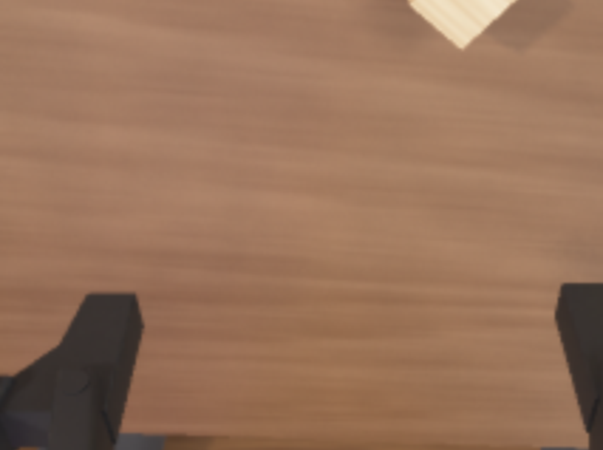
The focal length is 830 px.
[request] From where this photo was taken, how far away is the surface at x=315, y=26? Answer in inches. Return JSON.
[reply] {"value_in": 9.7}
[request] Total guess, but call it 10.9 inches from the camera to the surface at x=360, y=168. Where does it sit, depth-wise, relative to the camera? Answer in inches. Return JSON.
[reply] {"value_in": 11}
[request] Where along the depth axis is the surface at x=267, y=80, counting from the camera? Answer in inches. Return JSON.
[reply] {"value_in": 10.1}
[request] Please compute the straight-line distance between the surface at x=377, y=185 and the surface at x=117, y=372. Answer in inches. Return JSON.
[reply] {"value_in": 6.2}
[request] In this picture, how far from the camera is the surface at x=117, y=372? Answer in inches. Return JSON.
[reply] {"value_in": 5.6}
